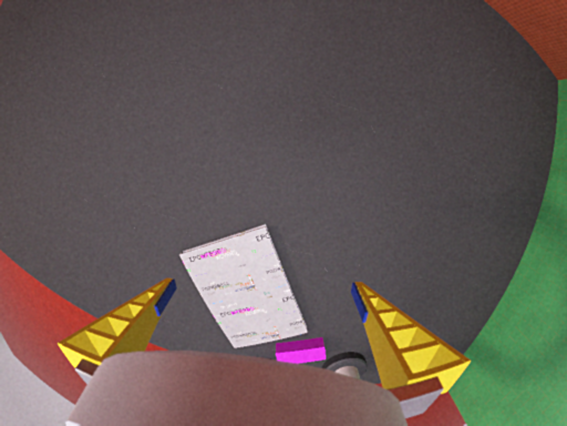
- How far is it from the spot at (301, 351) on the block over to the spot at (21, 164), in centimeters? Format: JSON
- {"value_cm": 68.1}
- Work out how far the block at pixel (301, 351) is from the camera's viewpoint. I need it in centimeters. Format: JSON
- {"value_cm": 34.7}
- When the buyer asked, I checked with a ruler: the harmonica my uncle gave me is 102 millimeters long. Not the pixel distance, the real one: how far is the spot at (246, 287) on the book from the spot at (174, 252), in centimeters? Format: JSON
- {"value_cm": 11.9}
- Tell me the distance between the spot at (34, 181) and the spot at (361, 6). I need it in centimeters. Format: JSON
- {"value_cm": 65.1}
